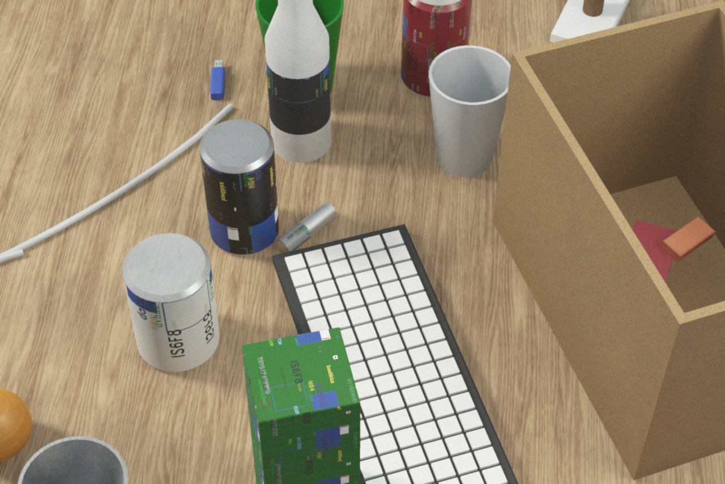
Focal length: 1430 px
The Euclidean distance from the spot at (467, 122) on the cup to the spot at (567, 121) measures 0.101 m.
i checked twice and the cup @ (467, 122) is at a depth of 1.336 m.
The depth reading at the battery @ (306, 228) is 1.344 m.
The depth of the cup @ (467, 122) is 1.336 m.
